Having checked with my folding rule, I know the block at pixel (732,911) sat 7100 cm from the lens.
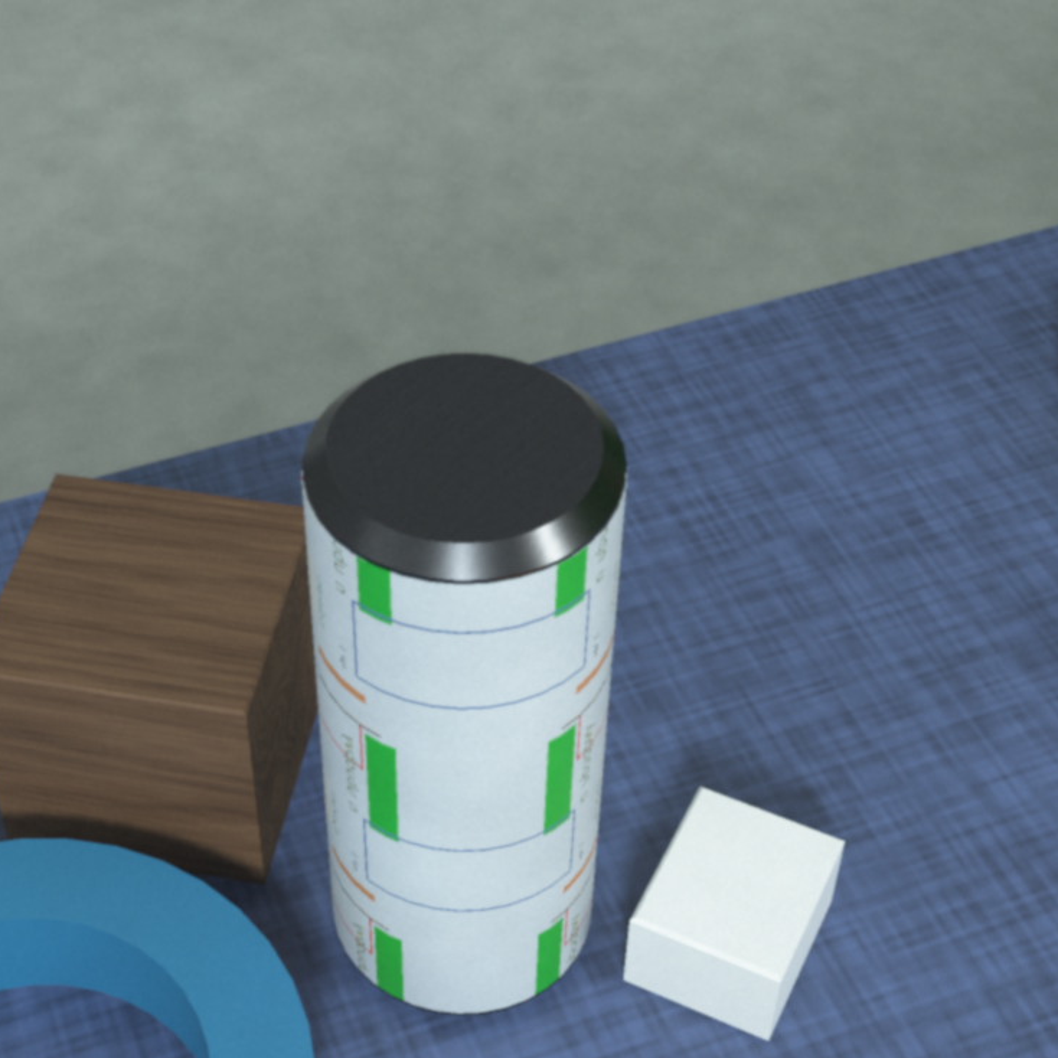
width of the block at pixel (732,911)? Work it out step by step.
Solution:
7100 cm can't be right, so I'll go by the picture.
Depth ≈ 41.4 cm
Edges: (653, 876), (811, 943)
Apparent span = √((811 − 653)² + (943 − 876)²) = 172 px
Focal length ≈ 2110 px
Physical span = depth × apparent span ÷ focal length = 41.4 × 172 ÷ 2110 = 3.4 cm
